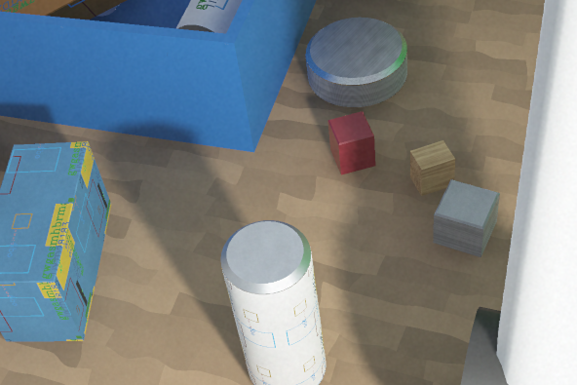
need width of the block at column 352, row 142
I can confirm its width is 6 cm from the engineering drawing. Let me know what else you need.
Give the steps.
Actual span = 6.0 cm (as stated)
So the width is 6.0 cm.
